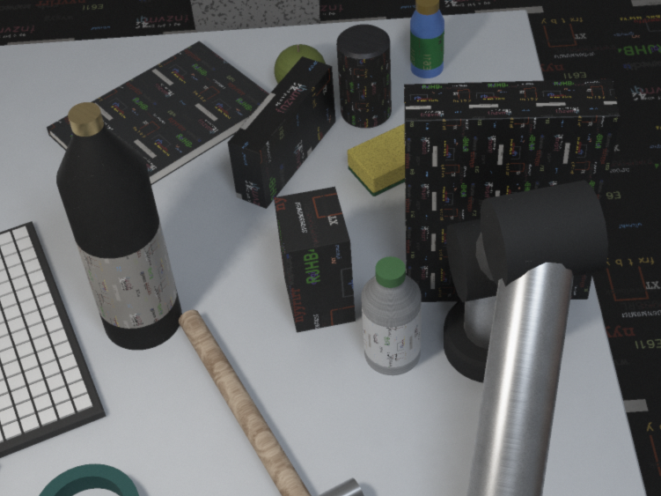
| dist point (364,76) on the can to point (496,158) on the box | 34 cm. |
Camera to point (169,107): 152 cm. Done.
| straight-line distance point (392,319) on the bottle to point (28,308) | 42 cm. |
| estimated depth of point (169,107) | 152 cm. |
